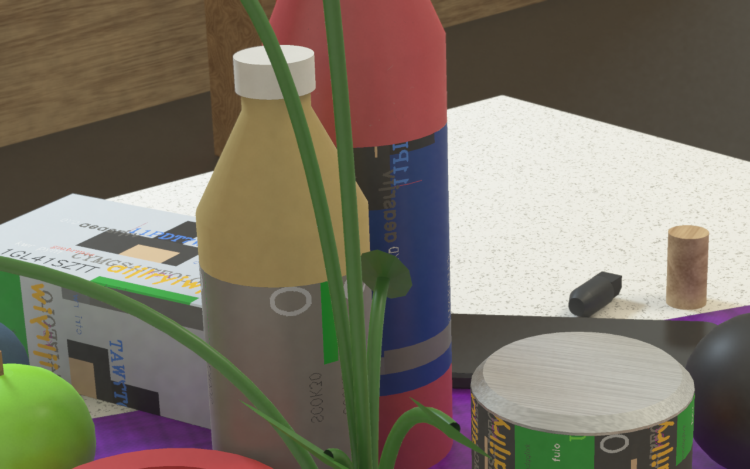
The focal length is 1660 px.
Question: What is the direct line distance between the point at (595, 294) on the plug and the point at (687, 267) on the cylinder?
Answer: 5.1 centimetres.

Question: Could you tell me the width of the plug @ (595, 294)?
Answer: 1.6 centimetres.

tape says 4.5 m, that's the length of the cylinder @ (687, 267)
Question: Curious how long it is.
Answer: 4.5 m can't be right. It looks like about 4.5 centimetres.

